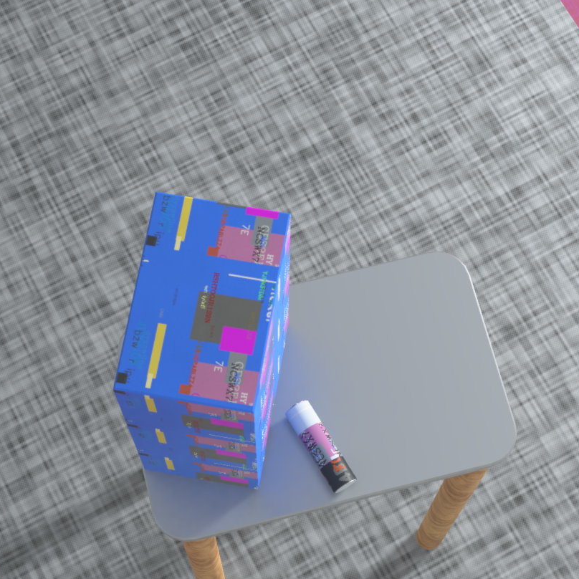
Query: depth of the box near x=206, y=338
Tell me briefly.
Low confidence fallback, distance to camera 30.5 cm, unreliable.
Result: I'd say 67 cm.
